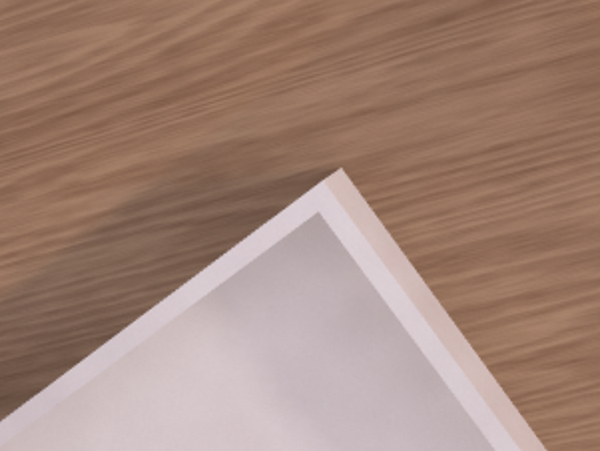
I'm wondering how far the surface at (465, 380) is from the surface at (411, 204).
about 0.065 m
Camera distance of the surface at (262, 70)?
about 0.273 m
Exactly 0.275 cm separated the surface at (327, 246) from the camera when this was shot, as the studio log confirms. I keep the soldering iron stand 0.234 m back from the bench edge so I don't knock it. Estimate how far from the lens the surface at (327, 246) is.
Roughly 0.275 m. The 0.275 cm figure must have the wrong number or unit.
